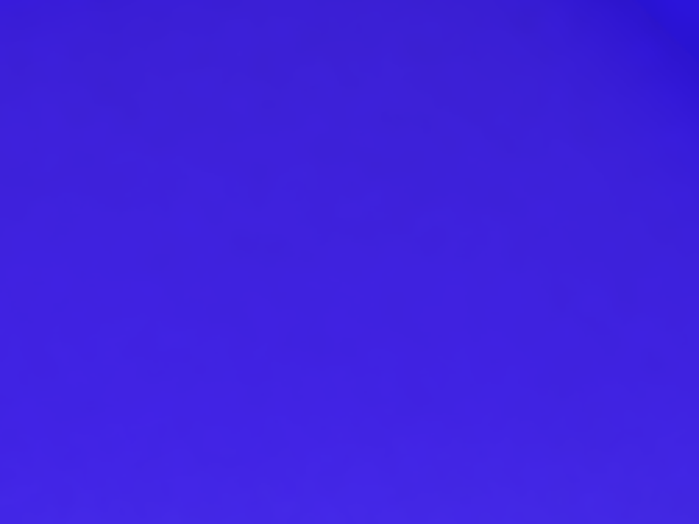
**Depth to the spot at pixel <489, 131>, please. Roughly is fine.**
Approximately 0.35 m.

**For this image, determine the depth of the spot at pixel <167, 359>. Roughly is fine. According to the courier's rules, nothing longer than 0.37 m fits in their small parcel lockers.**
Approximately 0.31 m.

